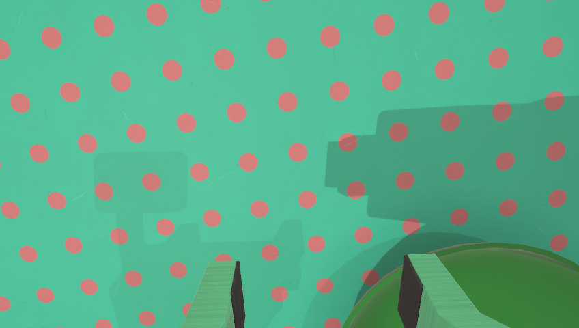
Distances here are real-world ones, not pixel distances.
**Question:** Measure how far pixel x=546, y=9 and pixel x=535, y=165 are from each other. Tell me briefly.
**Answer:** Around 3.6 inches.

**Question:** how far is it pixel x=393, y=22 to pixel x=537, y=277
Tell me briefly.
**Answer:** 7.1 inches

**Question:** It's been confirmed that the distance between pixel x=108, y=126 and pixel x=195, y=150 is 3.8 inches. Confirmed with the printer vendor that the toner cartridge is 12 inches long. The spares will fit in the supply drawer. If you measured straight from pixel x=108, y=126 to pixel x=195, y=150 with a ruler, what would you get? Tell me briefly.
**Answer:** It comes to 3.8 inches.

